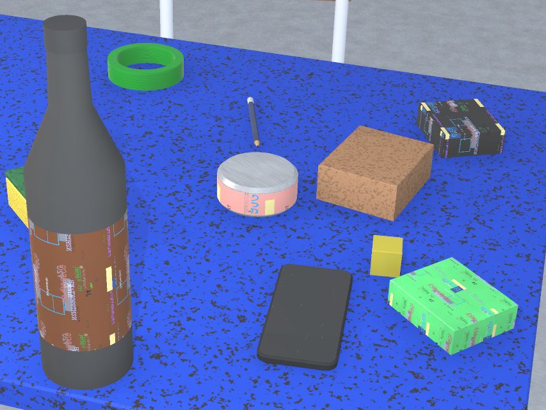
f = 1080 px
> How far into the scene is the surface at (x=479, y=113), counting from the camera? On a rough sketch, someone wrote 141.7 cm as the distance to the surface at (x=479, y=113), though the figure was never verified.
roughly 127 cm
